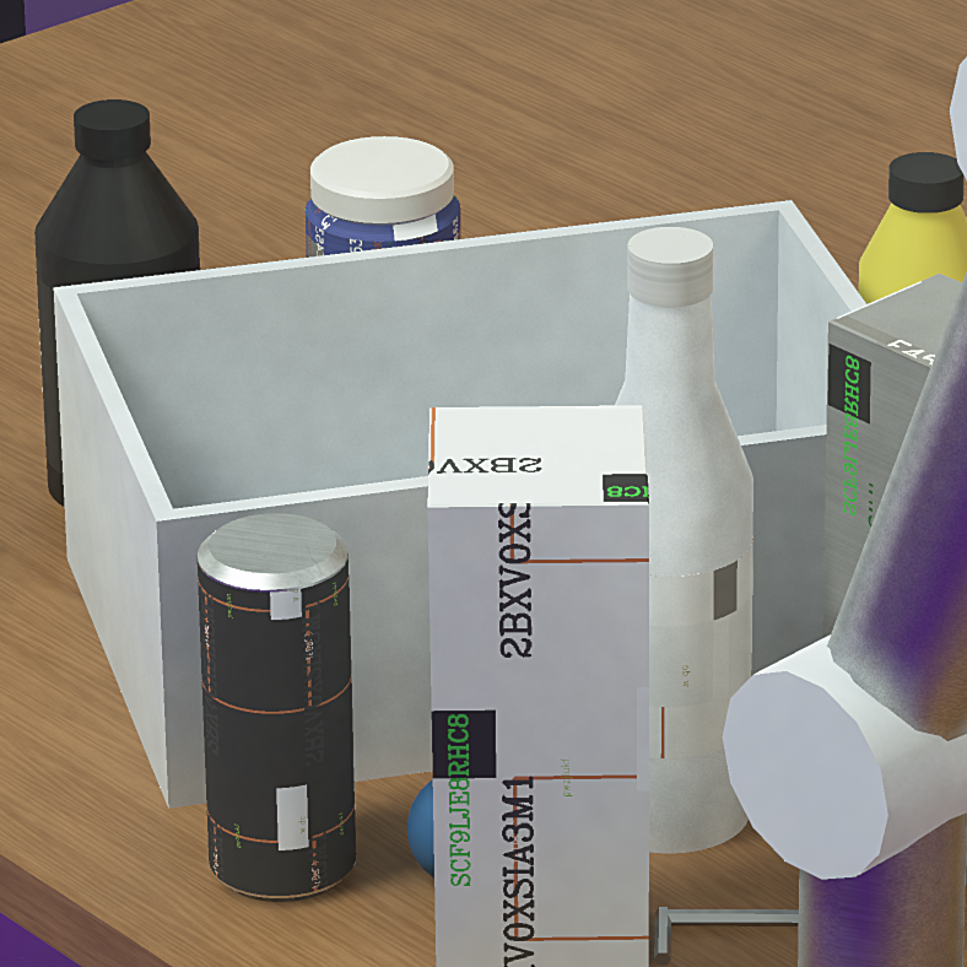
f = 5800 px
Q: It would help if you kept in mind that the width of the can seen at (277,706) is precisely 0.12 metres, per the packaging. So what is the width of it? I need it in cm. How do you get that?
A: True size = 12.0 cm (as stated)
There's nothing to calculate: the width is 12.0 cm.
